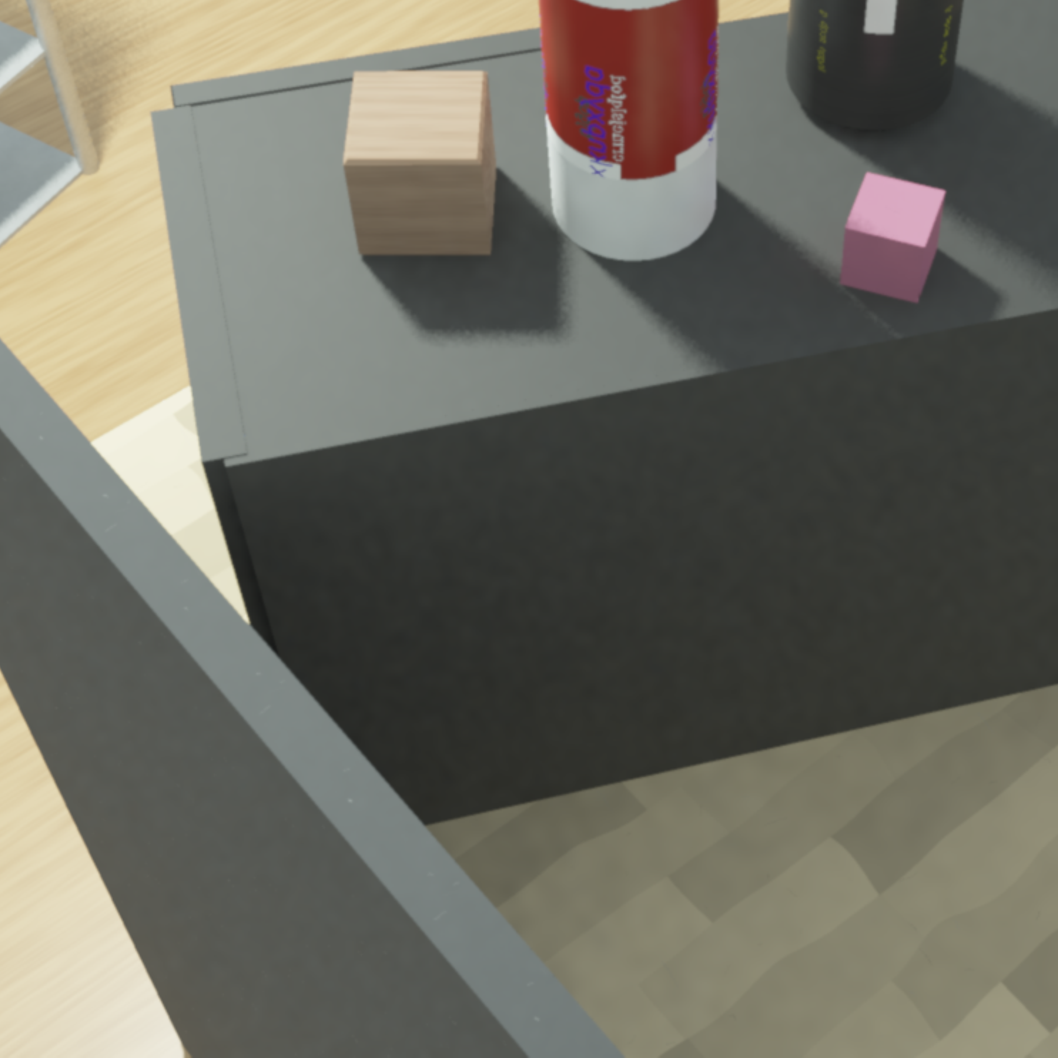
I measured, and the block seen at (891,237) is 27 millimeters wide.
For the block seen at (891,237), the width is 27 millimeters.
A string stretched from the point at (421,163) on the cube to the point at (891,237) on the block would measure 137 millimeters.
